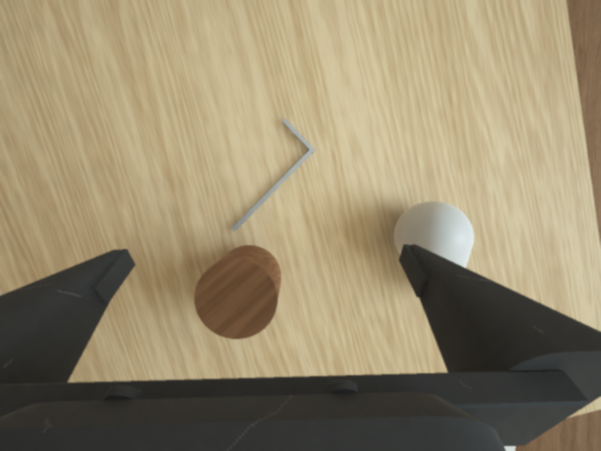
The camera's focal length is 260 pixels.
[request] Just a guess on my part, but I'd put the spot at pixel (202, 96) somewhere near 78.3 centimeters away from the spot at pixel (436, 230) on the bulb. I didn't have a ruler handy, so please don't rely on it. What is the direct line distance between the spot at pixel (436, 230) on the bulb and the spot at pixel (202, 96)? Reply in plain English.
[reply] Around 14.5 centimeters, point to point.
